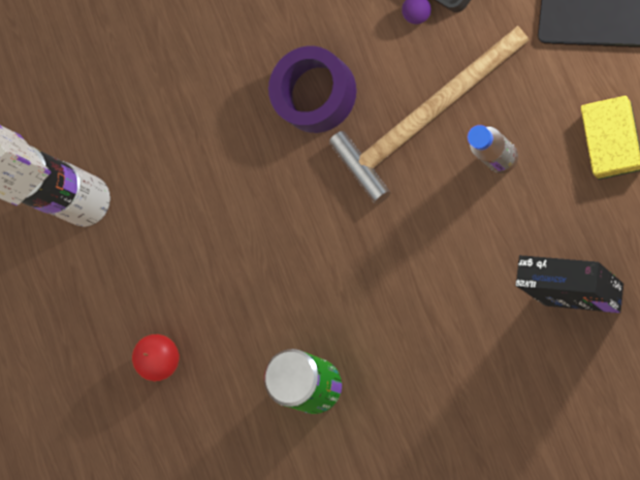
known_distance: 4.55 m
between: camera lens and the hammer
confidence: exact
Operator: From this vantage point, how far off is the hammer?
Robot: 4.55 m
